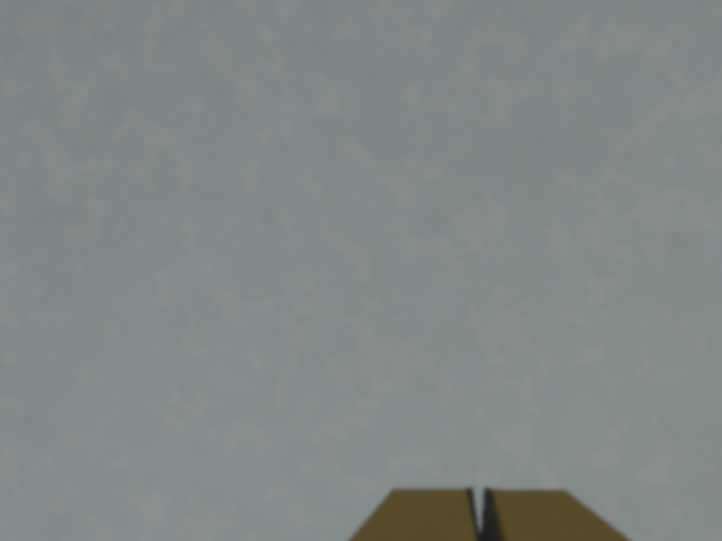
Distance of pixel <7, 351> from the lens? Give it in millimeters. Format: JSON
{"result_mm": 209}
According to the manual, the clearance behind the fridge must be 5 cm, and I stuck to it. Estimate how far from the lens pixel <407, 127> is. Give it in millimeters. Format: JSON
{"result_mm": 175}
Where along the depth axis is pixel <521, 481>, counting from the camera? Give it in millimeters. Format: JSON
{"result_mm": 182}
